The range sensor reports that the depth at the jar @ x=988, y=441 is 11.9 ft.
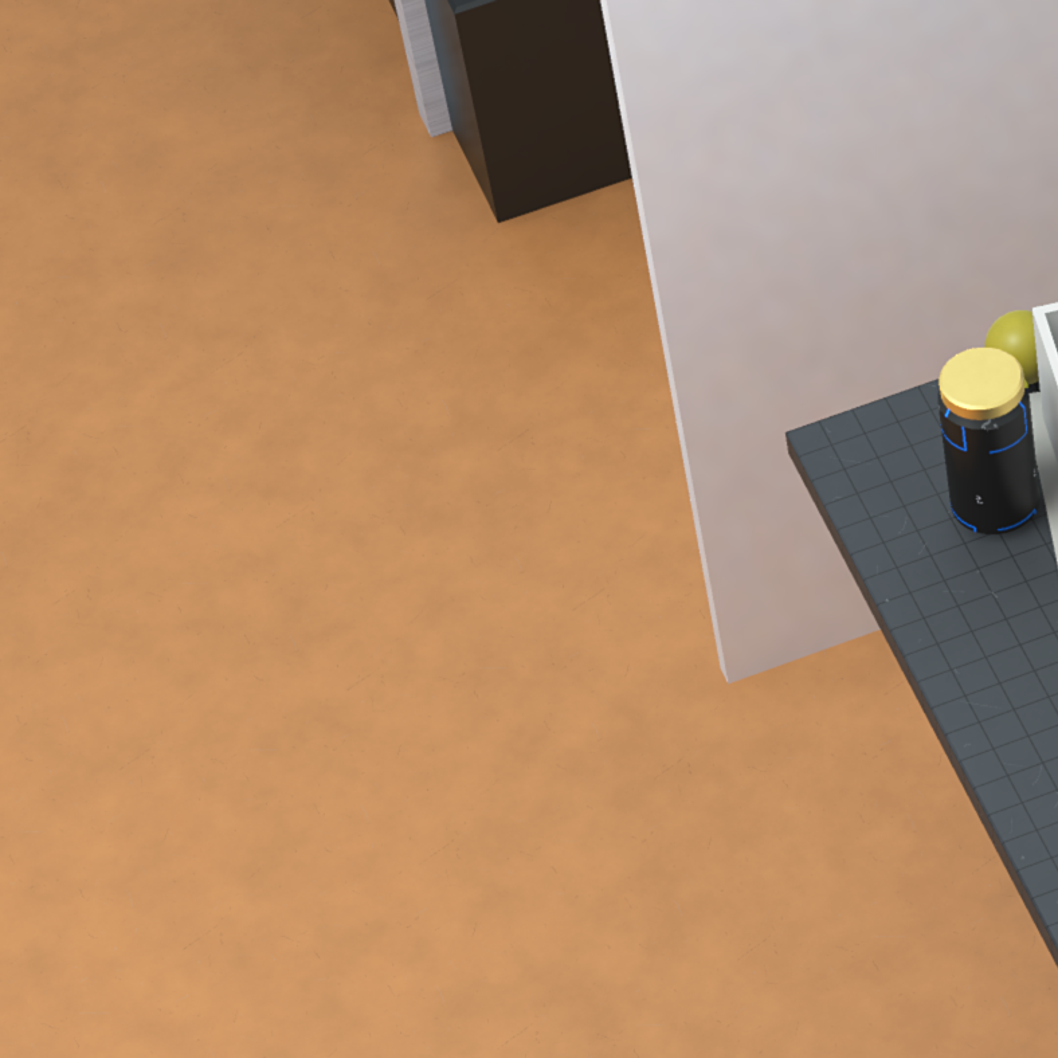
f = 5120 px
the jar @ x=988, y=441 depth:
11.9 ft.
